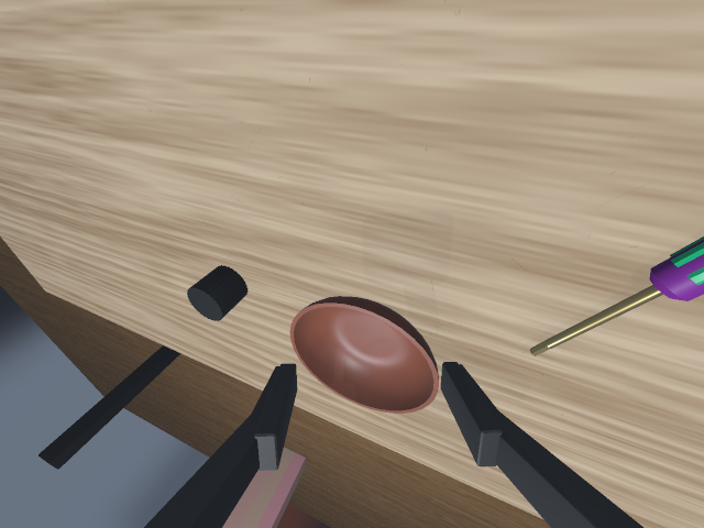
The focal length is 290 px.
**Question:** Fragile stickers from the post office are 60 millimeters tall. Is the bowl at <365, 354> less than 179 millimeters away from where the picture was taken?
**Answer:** no

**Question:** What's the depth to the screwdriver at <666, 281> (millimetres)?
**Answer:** 111 millimeters

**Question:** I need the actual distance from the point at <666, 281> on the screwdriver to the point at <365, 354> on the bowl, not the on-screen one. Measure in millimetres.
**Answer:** 173 millimeters

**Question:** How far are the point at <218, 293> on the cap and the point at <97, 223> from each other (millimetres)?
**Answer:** 175 millimeters

